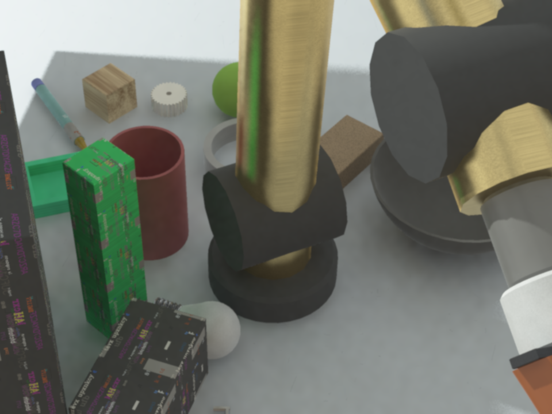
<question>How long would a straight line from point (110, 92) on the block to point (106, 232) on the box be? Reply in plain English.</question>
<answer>Straight-line distance, point (110, 92) on the block to point (106, 232) on the box: 12.6 inches.</answer>
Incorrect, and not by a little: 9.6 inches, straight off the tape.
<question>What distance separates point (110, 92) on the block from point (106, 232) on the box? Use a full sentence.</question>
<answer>As the crow flies, point (110, 92) on the block to point (106, 232) on the box is 9.6 inches.</answer>
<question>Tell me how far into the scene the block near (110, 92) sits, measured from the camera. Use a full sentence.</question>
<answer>The block near (110, 92) has a depth from the camera of 38.1 inches.</answer>
